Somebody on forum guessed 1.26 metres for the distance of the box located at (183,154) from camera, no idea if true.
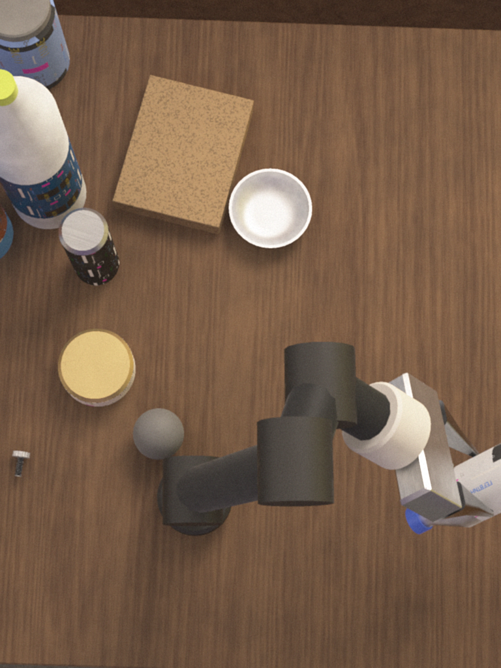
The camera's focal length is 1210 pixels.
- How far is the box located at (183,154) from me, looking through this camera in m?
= 1.42
